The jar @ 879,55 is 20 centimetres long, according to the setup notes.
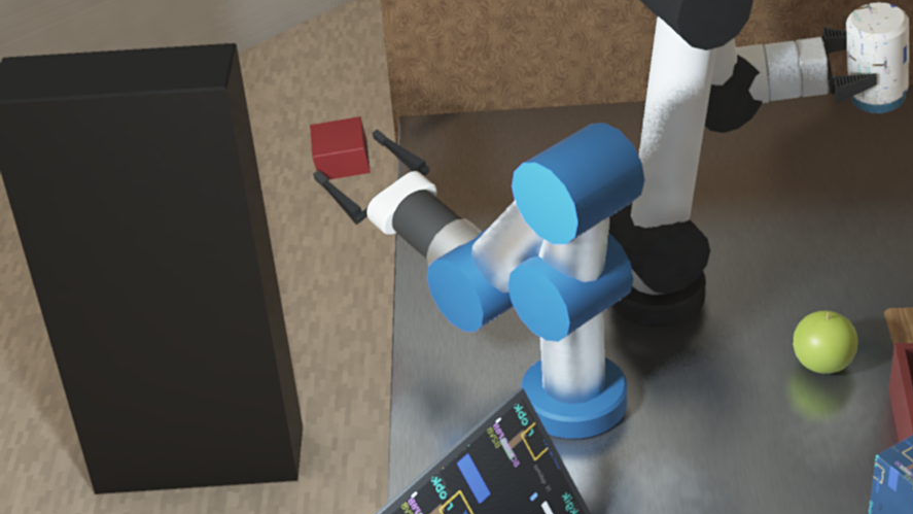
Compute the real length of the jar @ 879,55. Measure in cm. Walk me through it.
Real size: about 20.0 cm (your figure)
There's nothing to calculate: the length is 20.0 cm.
